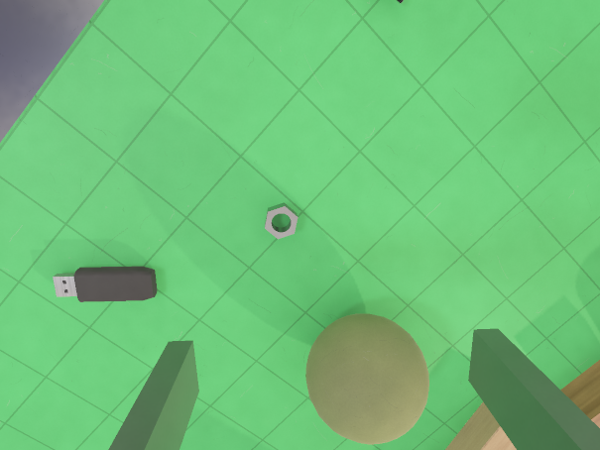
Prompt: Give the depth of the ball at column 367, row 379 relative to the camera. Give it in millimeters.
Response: about 170 millimeters

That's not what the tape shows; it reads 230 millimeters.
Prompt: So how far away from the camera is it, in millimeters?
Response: 230 millimeters

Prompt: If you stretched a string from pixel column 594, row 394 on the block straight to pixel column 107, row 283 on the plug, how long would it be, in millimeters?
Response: about 411 millimeters

